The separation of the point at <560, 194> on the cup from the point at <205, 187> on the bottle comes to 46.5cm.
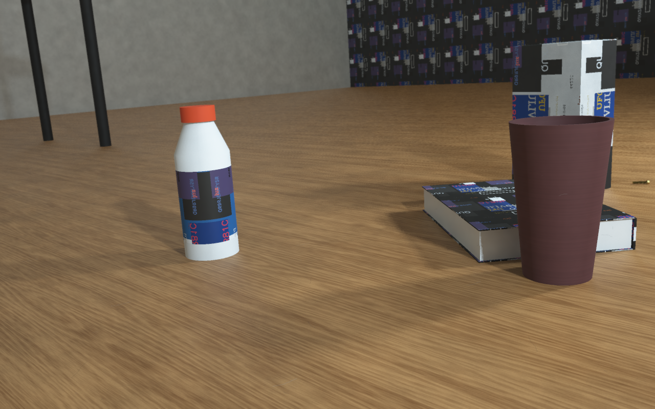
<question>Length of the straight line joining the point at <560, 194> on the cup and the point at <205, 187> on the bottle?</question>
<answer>46.5cm</answer>
